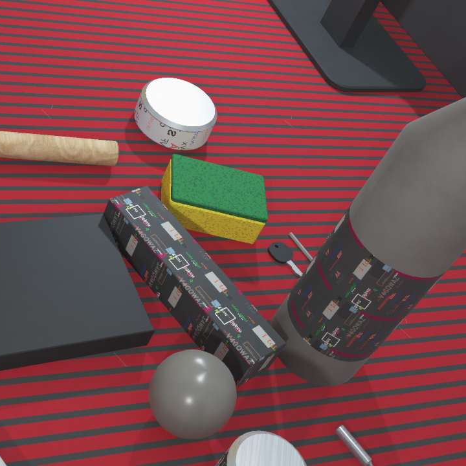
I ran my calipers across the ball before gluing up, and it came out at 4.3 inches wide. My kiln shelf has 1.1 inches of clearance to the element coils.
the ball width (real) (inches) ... 4.3
